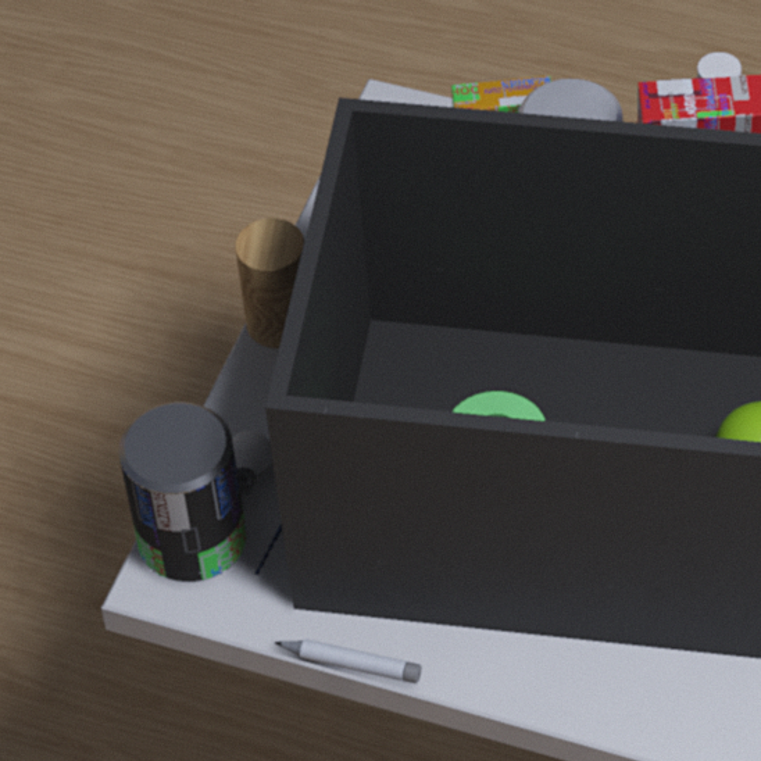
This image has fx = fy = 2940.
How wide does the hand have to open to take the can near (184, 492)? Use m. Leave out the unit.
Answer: 0.07
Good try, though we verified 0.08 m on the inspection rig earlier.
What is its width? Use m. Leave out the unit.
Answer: 0.08
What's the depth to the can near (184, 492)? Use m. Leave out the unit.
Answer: 2.09
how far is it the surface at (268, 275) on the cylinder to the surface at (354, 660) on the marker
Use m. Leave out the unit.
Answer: 0.32
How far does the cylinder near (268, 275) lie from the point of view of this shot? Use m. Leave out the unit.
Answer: 2.25
